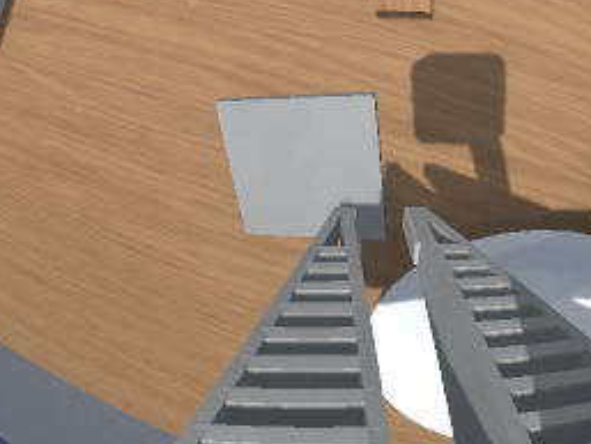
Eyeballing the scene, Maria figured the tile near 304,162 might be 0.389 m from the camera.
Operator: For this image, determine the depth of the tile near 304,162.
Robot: 0.254 m
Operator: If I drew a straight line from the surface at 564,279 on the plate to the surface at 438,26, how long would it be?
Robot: 0.152 m
